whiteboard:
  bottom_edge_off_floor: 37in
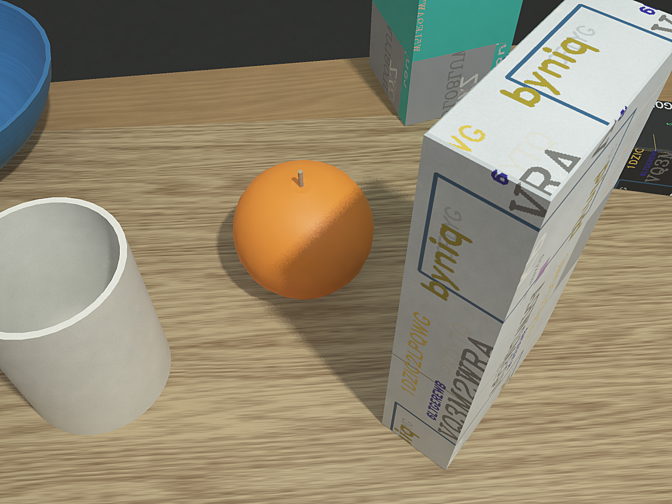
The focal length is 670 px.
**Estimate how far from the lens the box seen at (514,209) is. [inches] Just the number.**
6.9

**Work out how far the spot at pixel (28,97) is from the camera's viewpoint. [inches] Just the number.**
18

